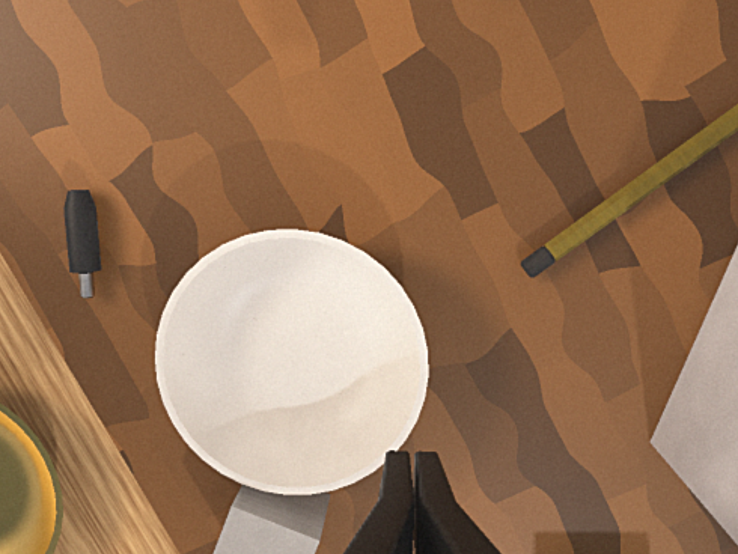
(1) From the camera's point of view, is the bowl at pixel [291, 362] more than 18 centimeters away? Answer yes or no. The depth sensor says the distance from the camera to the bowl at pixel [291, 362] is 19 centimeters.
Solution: Yes
